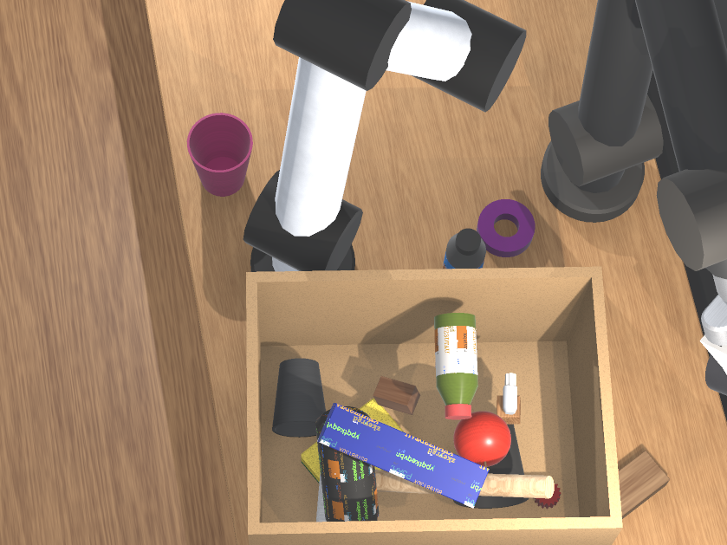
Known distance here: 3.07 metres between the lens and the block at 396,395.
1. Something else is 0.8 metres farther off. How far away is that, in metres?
3.87
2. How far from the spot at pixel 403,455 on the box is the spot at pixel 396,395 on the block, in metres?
0.24
